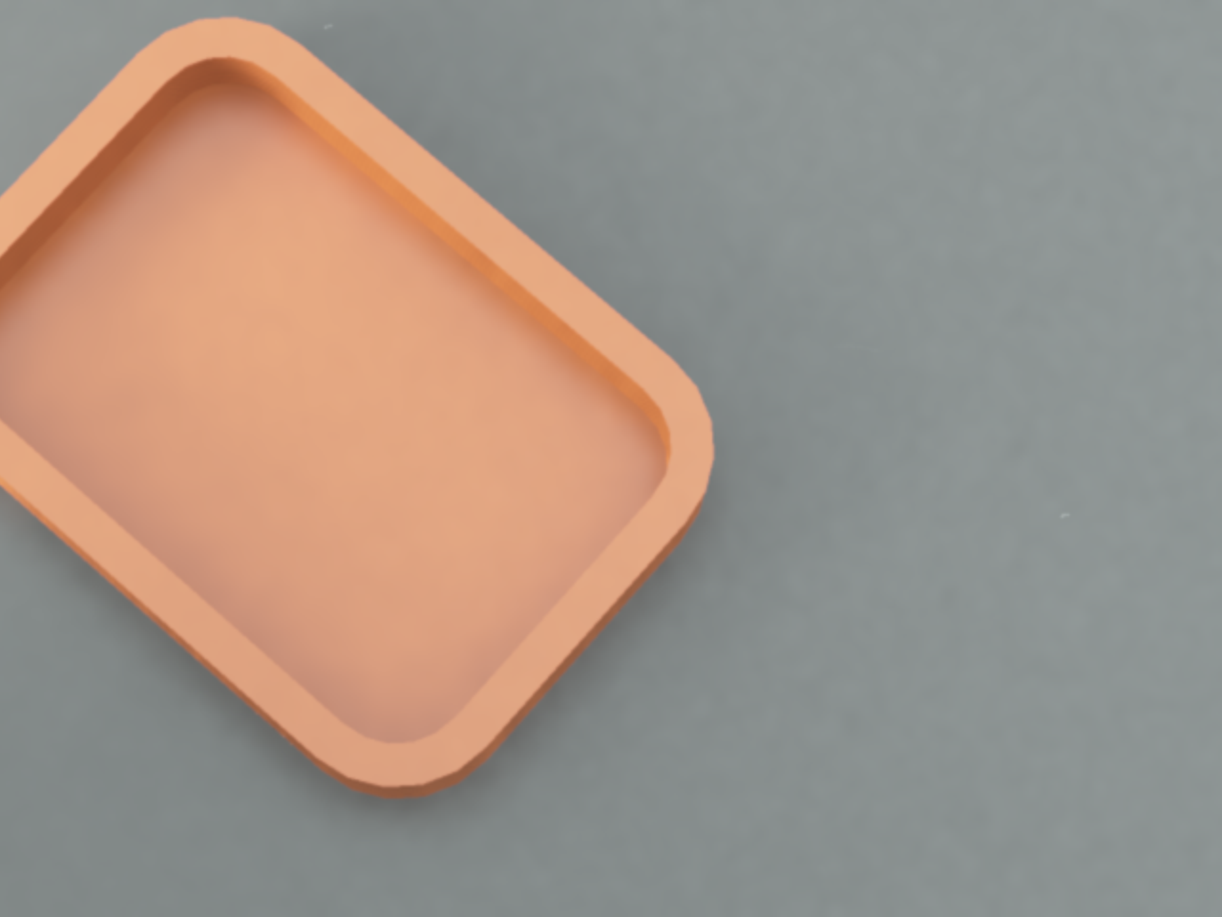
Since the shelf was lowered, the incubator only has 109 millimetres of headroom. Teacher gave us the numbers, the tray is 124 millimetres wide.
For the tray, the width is 124 millimetres.
